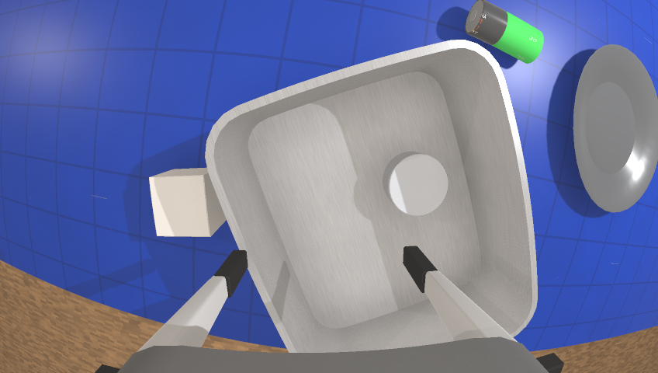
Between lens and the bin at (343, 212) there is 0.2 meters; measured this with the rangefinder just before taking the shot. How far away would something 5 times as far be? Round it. 1 meter
